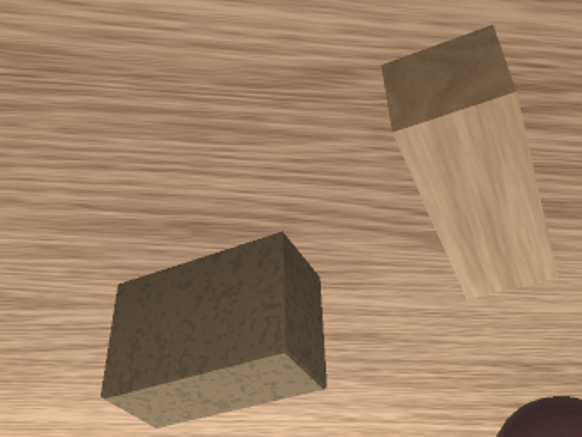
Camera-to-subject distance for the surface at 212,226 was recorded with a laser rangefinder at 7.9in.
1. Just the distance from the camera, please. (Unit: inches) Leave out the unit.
7.9
